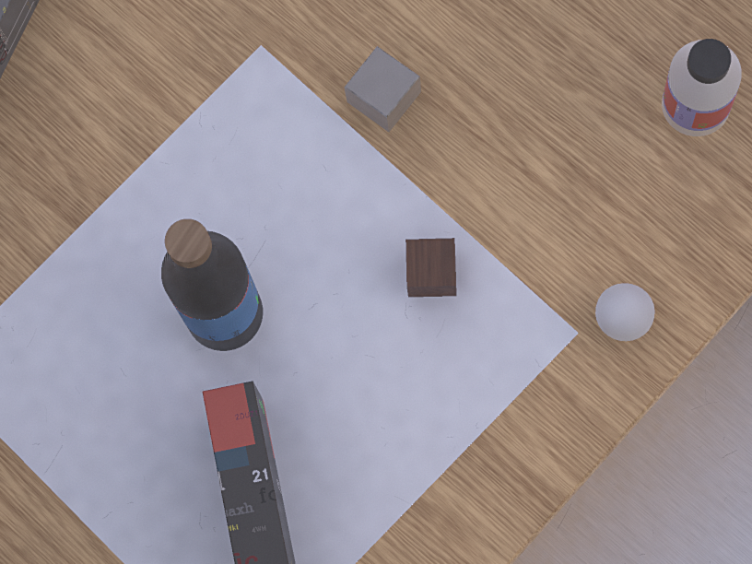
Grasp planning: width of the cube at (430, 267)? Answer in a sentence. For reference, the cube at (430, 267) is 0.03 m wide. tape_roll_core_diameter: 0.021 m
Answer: The cube at (430, 267) measures 0.03 m across.
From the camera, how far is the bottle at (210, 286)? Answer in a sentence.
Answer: The camera is separated from the bottle at (210, 286) by 1.33 m.
